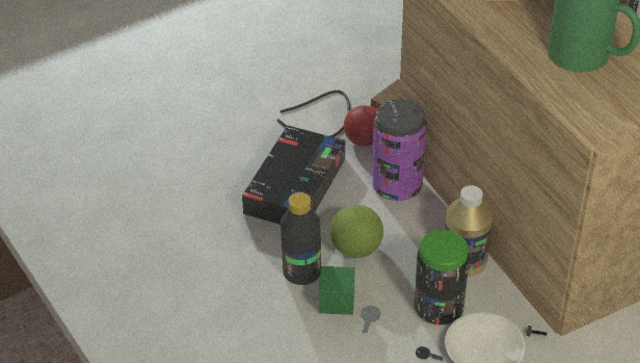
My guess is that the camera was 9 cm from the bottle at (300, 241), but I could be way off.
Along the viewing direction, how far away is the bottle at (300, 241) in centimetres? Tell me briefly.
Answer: Somewhere near 163 cm.
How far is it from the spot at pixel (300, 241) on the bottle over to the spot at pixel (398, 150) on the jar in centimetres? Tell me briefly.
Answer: Straight line: 22 cm.
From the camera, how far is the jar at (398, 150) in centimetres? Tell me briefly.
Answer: 173 cm, roughly.
